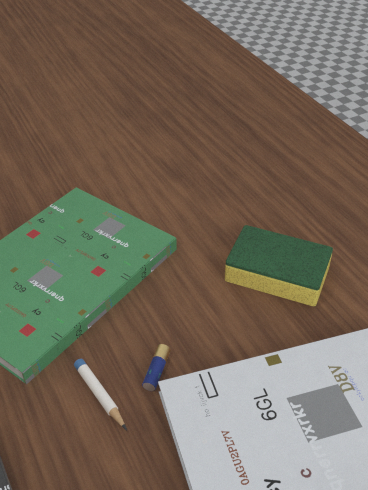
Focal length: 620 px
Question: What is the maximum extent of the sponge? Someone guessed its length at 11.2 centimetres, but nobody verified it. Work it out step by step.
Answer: Depth ≈ 71.1 cm
Edges: (231, 250), (325, 277)
Size in the image = sqrt((325 - 231)^2 + (277 - 250)^2) = 98 px
True size = depth * size in the image / focal length = 71.1 * 98 / 620 = 11.2 cm
